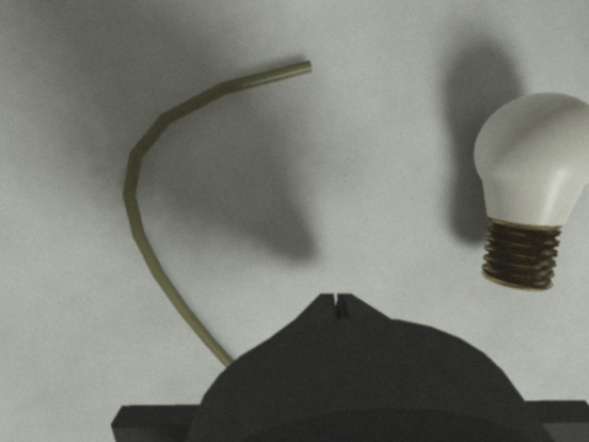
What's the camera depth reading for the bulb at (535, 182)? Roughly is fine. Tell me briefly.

Somewhere near 4 inches.

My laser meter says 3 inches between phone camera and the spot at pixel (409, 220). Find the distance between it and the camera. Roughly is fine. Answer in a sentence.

It's 3 inches away.

